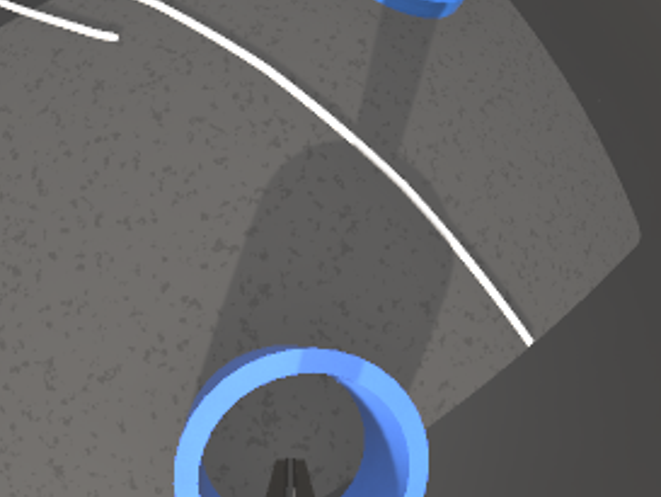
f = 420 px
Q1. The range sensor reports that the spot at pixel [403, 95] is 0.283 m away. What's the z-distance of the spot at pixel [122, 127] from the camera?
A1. 0.226 m

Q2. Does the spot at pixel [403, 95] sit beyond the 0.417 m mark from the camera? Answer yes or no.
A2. No

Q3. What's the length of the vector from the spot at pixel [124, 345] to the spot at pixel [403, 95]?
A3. 0.24 m

